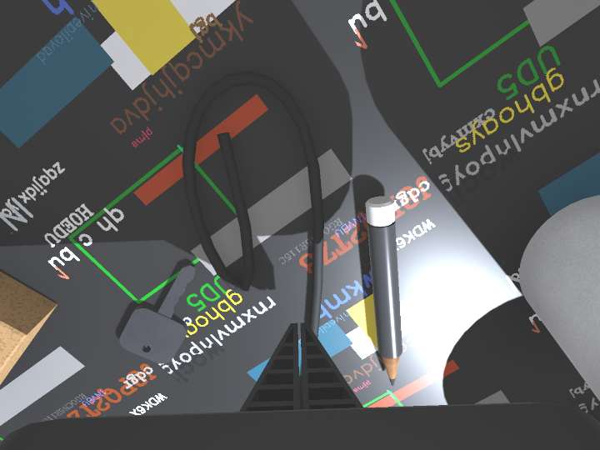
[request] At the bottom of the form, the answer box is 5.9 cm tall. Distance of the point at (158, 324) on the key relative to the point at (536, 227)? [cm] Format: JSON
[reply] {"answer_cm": 16.7}
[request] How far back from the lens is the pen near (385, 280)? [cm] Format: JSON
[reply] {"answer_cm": 15.4}
